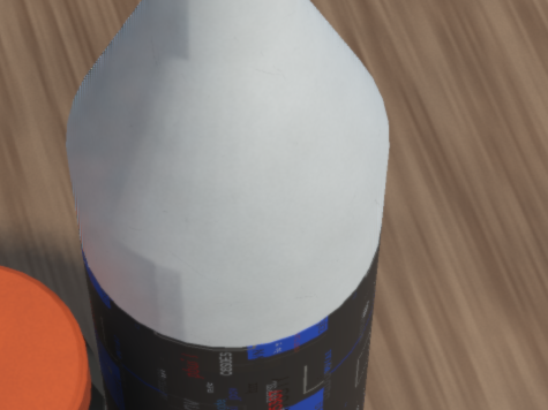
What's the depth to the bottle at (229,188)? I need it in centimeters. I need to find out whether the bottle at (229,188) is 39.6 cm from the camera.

44 cm.

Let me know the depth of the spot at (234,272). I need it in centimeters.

45.4 cm.

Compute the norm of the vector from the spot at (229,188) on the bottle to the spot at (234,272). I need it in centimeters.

2.3 cm.

